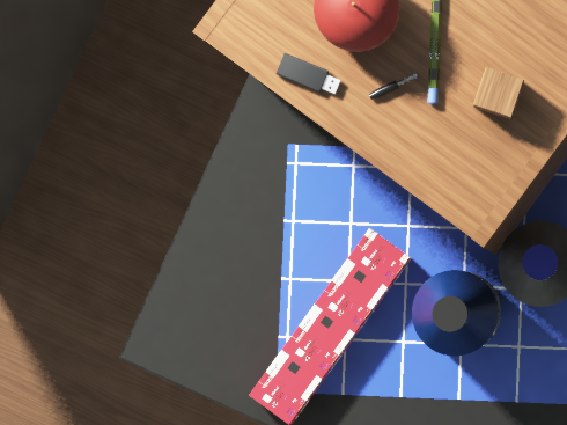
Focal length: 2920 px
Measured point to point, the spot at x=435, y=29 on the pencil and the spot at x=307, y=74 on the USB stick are 0.11 metres apart.
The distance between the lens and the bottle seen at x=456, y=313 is 2.47 metres.
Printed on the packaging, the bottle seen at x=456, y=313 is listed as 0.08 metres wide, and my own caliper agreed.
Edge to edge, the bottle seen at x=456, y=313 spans 0.08 metres.
